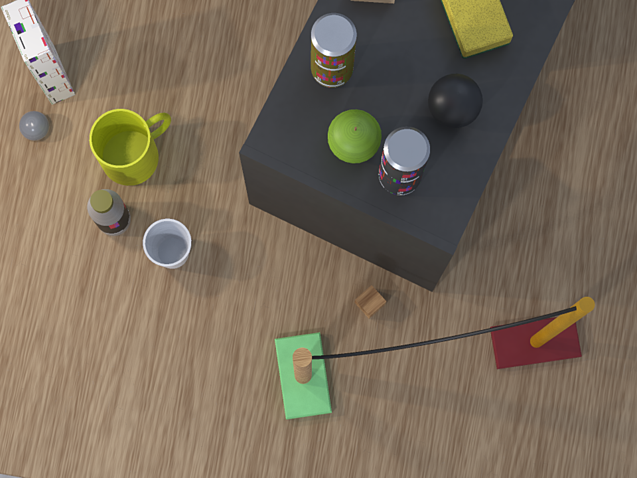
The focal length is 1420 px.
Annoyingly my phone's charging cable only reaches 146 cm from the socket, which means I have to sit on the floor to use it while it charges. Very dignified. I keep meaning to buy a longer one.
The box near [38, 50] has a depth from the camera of 189 cm.
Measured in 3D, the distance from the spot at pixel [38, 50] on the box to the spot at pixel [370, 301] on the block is 57 cm.
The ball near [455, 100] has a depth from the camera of 171 cm.
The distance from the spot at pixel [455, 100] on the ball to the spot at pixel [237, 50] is 50 cm.
